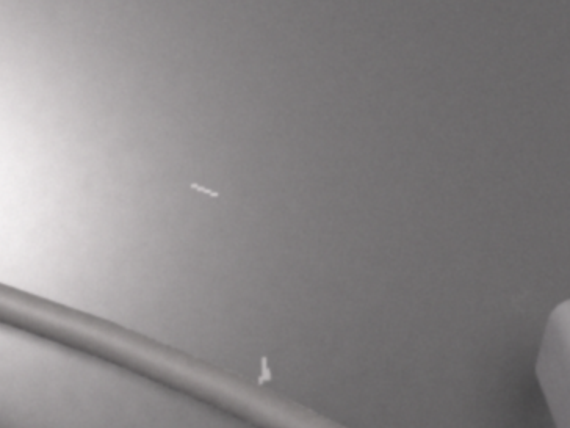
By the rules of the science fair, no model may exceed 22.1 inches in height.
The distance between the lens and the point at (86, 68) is 6.1 inches.
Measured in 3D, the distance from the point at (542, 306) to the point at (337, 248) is 1.5 inches.
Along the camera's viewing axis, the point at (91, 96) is 6 inches out.
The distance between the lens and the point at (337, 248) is 5.4 inches.
